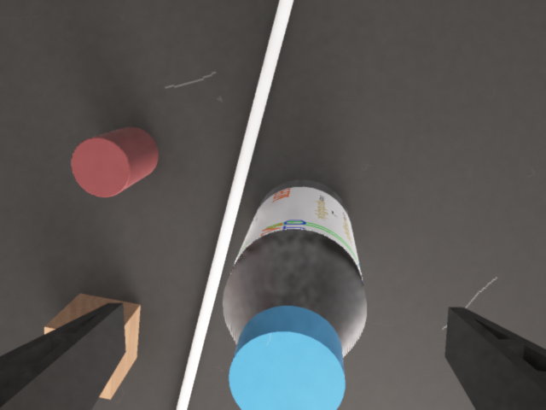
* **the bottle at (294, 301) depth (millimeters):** 130
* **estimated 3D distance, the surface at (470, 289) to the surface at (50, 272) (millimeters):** 229
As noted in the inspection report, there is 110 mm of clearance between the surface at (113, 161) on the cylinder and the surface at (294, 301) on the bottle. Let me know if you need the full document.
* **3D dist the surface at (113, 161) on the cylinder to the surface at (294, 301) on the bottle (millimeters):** 110
